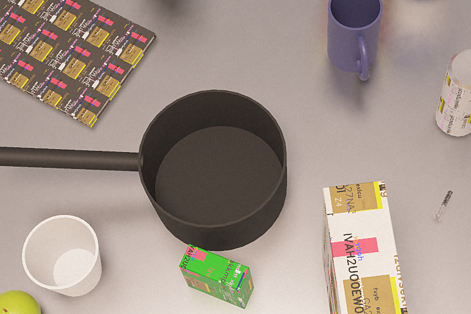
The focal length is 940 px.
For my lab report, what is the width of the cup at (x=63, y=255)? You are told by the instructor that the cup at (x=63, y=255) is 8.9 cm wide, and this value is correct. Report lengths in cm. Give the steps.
True size = 8.9 cm (as stated)
There's nothing to calculate: the width is 8.9 cm.
